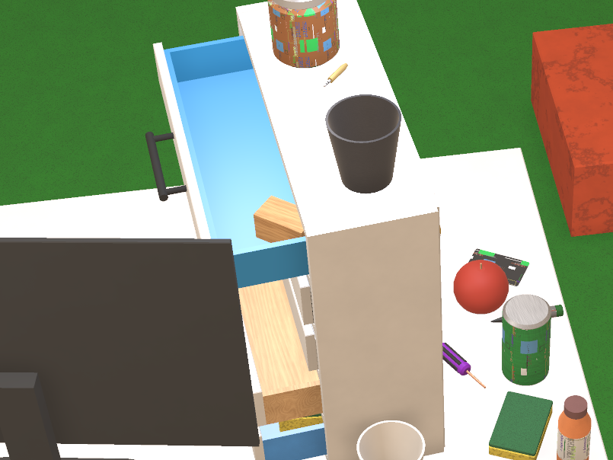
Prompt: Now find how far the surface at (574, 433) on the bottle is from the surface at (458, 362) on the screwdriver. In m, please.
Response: About 0.24 meters.

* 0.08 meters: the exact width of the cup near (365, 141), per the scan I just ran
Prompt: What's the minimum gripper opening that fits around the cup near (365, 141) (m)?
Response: 0.08 meters.

